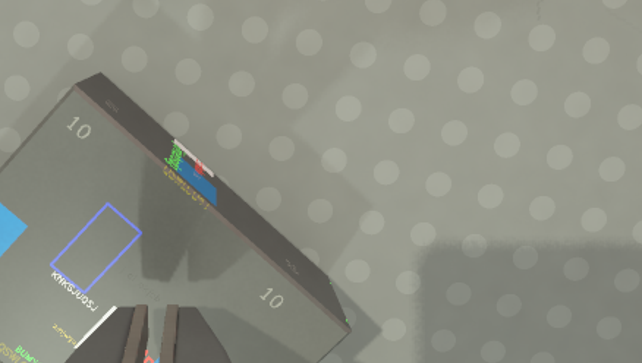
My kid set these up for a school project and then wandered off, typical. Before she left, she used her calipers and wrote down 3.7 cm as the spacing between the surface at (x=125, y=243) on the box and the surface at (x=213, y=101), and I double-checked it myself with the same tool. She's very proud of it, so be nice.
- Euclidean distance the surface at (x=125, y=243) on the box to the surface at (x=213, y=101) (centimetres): 3.7
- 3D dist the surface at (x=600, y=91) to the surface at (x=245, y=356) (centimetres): 9.1
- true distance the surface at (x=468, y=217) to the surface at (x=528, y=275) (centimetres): 1.9
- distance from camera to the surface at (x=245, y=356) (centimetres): 11.3
